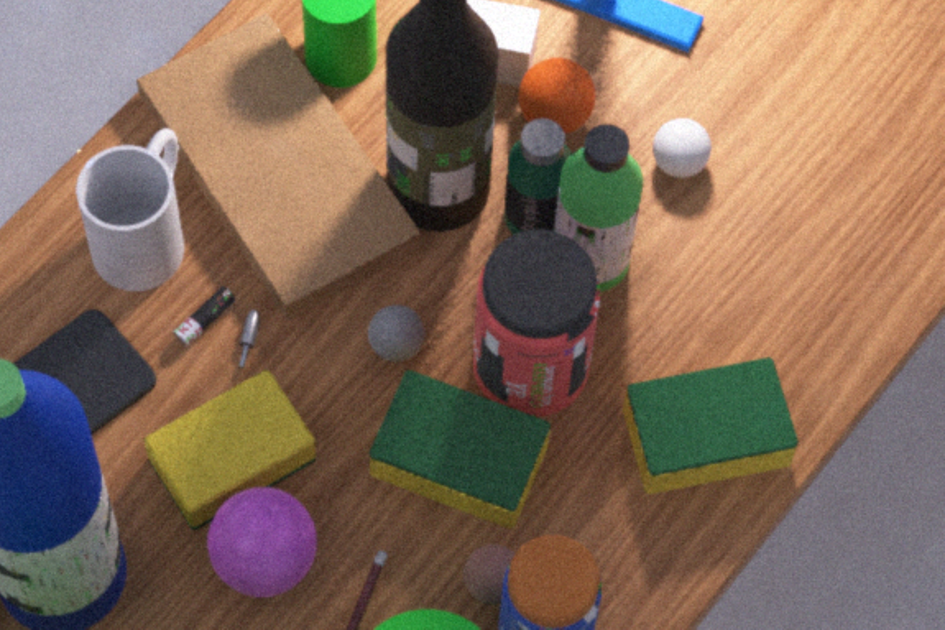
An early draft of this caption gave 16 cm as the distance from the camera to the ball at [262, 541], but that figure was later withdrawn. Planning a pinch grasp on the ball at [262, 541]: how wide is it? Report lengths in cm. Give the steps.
Distance ≈ 163.6 cm
Endpoints: (223, 581), (300, 504)
Apparent size = sqrt((300 - 223)^2 + (581 - 504)^2) = 109 px
Focal length ≈ 2480 px
Real size = distance * apparent size / focal length = 163.6 * 109 / 2480 = 7.2 cm
